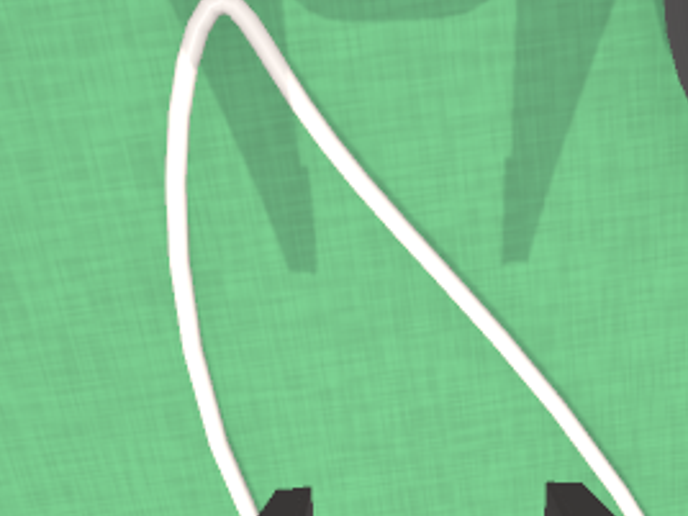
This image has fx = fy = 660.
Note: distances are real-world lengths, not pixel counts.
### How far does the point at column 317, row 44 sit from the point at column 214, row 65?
about 33 mm

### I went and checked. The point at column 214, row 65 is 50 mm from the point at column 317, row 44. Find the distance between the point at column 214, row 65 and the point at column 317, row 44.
50 mm

